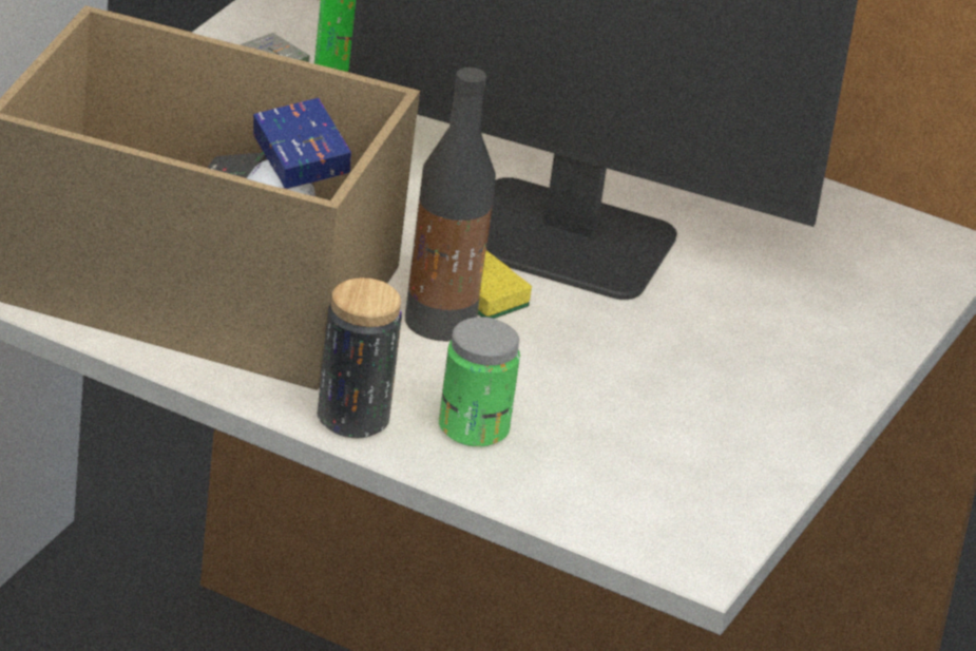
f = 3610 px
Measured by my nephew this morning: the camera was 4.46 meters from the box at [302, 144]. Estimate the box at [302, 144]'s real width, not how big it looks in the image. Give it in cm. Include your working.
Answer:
Distance from the camera = 446.0 cm (as stated)
Opposite edges: (263, 153), (339, 133)
Span in pixels = sqrt((339 - 263)**2 + (153 - 133)**2) = 79 px
Real span = distance from the camera * span in pixels / focal length = 446.0 * 79 / 3610 = 9.8 cm
